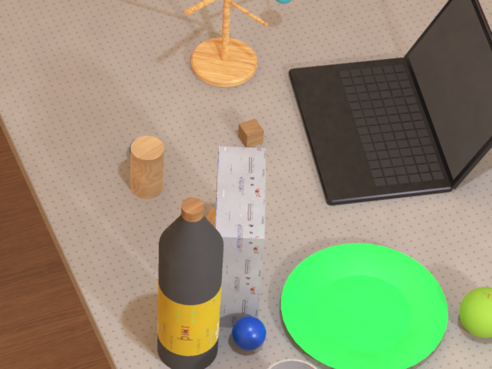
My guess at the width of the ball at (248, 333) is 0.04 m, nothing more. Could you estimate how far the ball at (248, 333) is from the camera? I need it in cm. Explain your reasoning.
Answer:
Real span ≈ 4.9 cm
Edges: (232, 333), (265, 333)
Span in pixels = 265 - 232 = 33 px
Focal length ≈ 1770 px
Distance = focal length · real span / span in pixels = 1770 · 4.9 / 33 = 262.8 cm
